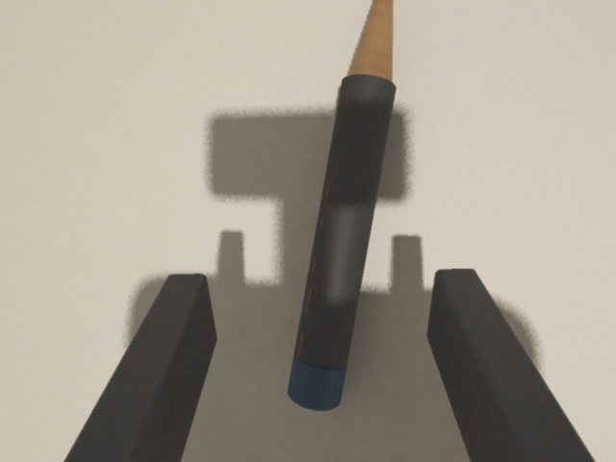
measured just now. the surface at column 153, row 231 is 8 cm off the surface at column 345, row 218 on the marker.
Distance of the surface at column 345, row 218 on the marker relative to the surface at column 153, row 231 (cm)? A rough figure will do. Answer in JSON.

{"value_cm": 8}

